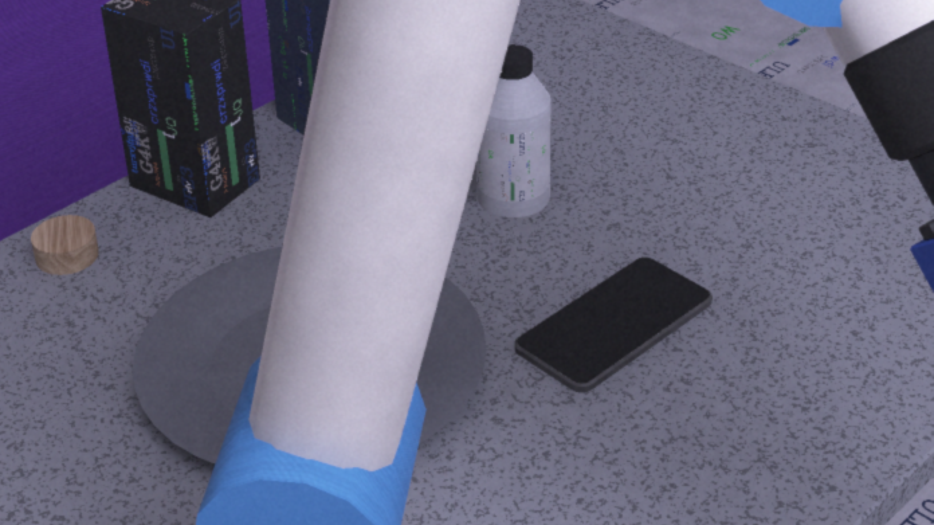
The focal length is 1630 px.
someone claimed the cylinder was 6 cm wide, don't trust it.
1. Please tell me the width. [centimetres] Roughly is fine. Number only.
5
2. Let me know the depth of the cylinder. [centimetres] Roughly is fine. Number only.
121
